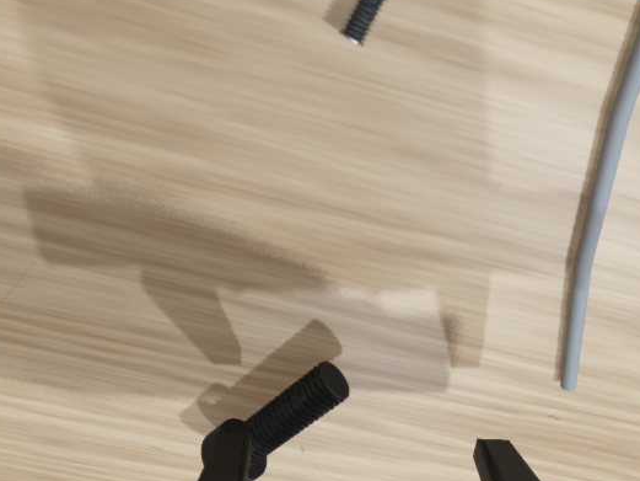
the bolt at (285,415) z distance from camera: 13.6 centimetres
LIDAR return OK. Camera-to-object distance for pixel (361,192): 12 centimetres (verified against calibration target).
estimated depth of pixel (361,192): 12 centimetres
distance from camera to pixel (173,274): 12.9 centimetres
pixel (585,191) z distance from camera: 12.1 centimetres
